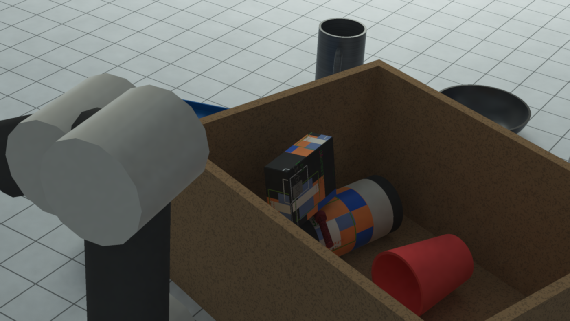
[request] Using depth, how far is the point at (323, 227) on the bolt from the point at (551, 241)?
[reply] Roughly 9.1 in
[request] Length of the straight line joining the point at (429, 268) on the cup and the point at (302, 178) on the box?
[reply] Roughly 6.1 in
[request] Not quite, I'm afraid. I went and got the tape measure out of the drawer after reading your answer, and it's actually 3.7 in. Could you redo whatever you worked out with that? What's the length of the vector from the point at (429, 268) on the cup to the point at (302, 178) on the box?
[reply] 3.7 in
